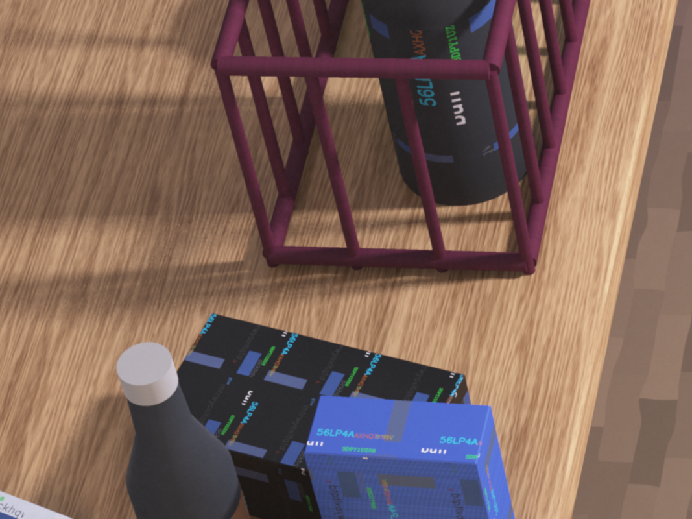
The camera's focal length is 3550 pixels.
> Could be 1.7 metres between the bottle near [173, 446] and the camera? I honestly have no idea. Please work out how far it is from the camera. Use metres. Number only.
1.91
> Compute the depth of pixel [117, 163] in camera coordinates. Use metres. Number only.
2.32
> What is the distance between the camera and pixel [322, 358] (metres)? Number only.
2.09
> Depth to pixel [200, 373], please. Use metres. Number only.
2.1
